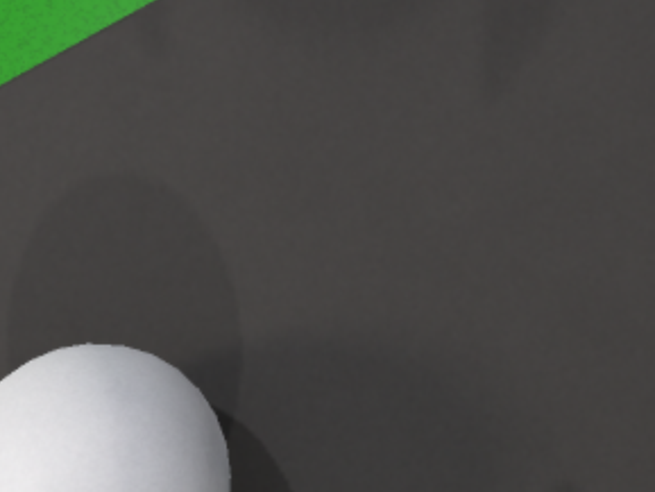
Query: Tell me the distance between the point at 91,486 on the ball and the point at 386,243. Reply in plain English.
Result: Straight-line distance, the point at 91,486 on the ball to the point at 386,243: 90 mm.
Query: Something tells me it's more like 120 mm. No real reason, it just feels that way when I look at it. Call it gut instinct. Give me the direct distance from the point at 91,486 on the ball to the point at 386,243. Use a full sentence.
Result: The Euclidean distance from the point at 91,486 on the ball to the point at 386,243 measures 90 mm.
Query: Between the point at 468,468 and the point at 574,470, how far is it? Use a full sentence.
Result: The distance from the point at 574,470 to the point at 468,468 is 24 mm.
